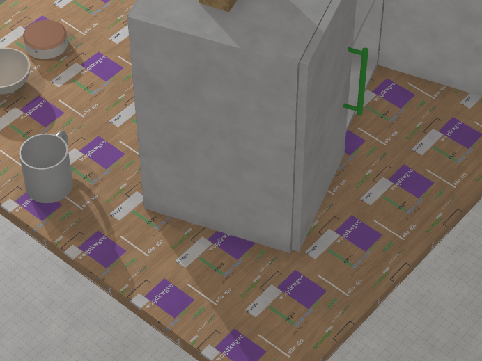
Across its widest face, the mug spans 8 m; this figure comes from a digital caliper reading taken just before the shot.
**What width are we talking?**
I think there's been a mix-up: it looks like 8 cm, not 8 m.

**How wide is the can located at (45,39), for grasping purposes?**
8 cm

